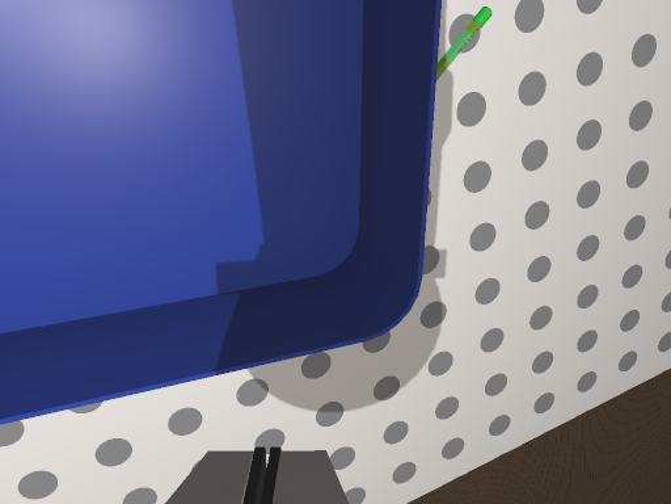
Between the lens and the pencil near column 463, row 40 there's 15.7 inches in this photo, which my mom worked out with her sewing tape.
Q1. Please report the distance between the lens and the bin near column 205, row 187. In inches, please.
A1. 14.8 inches.

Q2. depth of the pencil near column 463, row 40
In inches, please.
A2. The depth is 15.7 inches.

